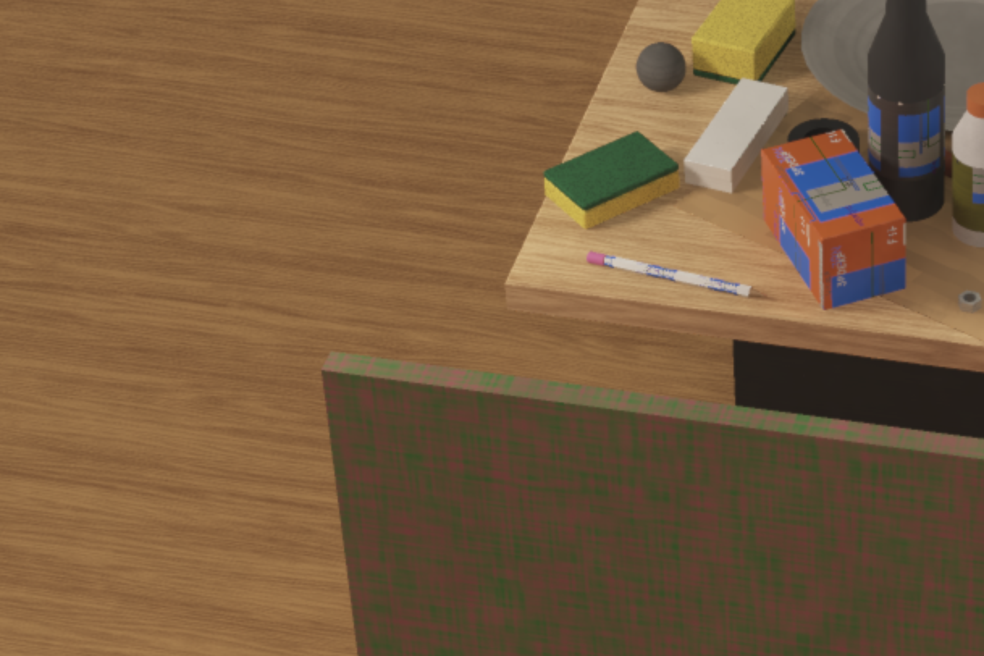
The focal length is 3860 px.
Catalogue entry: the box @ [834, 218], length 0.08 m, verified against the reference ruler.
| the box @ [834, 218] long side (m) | 0.08 |
